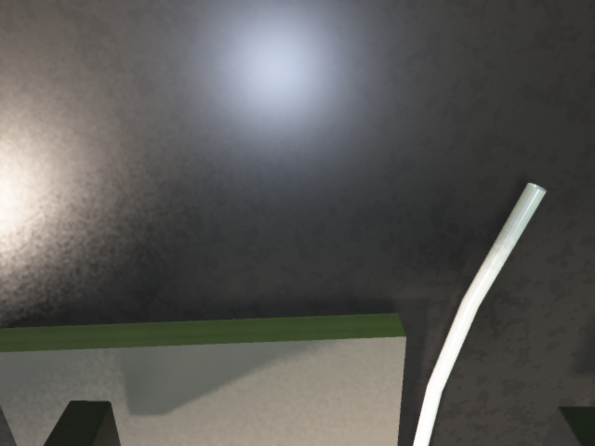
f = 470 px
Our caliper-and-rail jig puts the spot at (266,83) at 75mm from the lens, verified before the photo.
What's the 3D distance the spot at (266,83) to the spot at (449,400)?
roughly 79mm
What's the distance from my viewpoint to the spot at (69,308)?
roughly 93mm
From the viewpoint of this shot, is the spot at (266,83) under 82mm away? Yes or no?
yes
